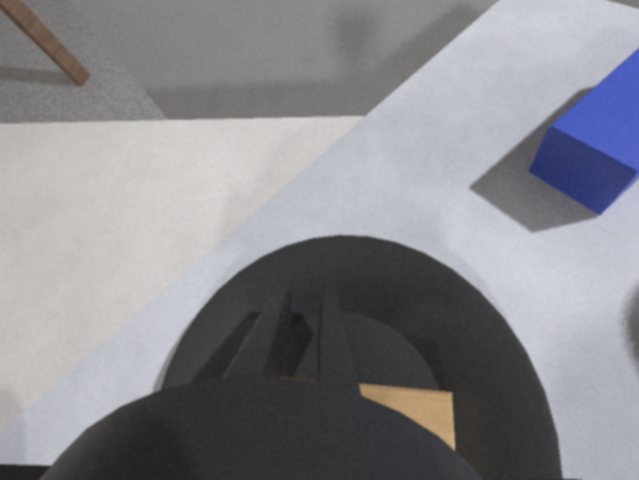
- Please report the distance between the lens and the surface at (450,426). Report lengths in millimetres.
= 128
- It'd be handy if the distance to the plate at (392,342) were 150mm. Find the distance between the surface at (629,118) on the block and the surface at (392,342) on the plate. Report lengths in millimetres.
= 135
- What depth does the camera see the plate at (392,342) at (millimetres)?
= 164
